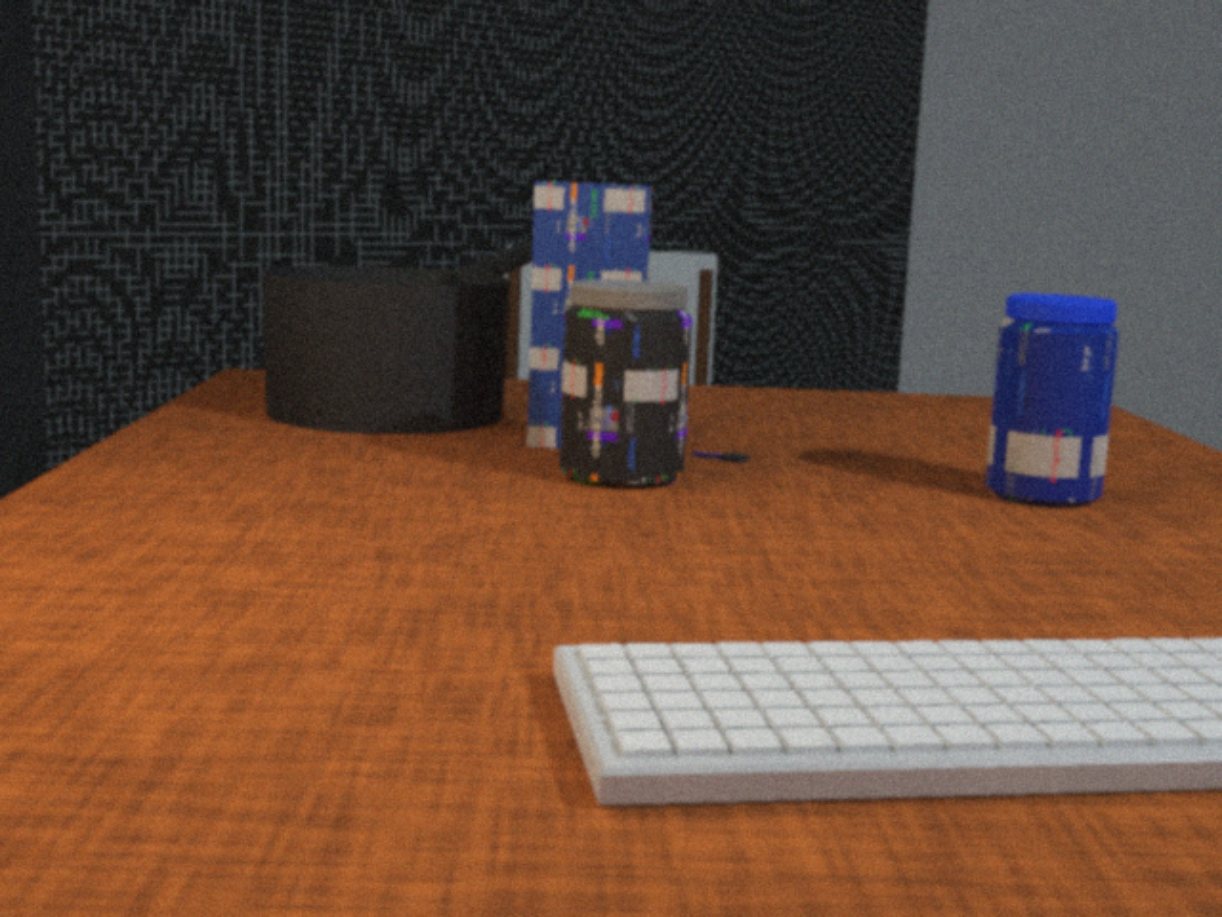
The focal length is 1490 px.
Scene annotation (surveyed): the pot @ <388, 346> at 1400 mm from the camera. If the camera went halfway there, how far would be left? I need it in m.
Going by the figure you gave, it's 0.7 m.
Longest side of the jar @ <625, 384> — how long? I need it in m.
It's 0.168 m long.
